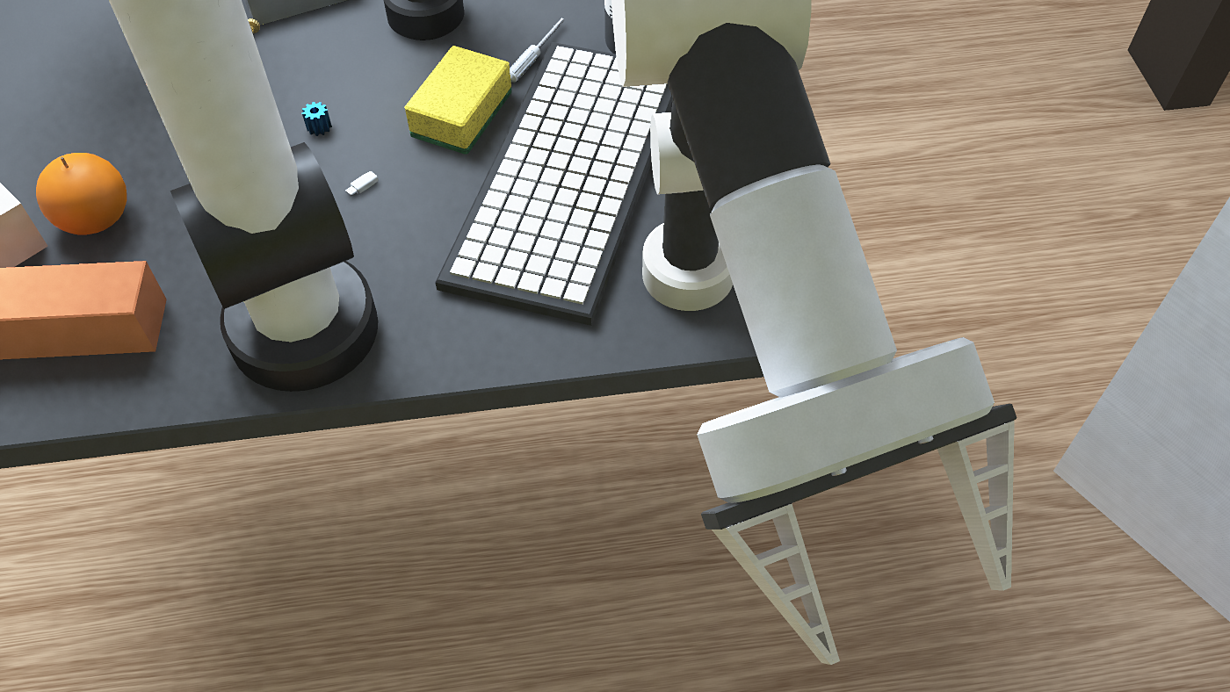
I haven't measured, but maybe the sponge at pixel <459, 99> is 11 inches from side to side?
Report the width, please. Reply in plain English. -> Width-wise, the sponge at pixel <459, 99> comes in at 2.6 inches.
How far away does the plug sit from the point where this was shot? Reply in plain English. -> The distance from the camera to the plug is 38.2 inches.
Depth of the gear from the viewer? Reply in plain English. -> The camera sees the gear at a depth of 39.4 inches.
